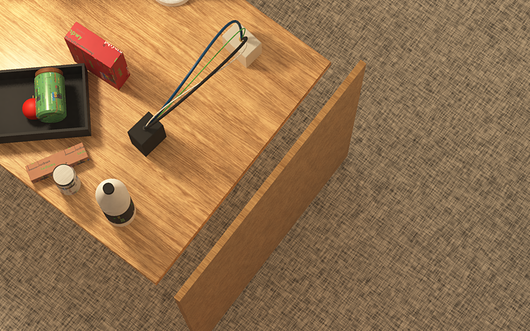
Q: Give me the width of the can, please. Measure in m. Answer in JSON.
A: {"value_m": 0.06}
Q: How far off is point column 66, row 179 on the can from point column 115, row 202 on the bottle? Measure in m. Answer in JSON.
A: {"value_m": 0.23}
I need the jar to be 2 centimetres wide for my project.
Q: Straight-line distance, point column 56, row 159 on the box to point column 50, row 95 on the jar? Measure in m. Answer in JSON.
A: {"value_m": 0.19}
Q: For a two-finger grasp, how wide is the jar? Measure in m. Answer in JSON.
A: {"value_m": 0.08}
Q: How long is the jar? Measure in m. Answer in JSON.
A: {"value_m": 0.16}
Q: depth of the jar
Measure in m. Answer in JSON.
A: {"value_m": 3.99}
